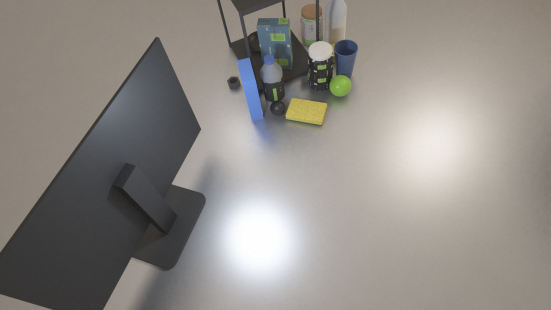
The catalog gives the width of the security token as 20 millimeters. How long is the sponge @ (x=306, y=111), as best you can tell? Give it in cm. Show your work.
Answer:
Depth ≈ 114.1 cm
Edge pixels: (288, 108), (324, 114)
Size in the image = √((324 − 288)² + (114 − 108)²) = 36 px
Focal length ≈ 380 px
Actual size = depth × size in the image / focal length = 114.1 × 36 / 380 = 10.8 cm
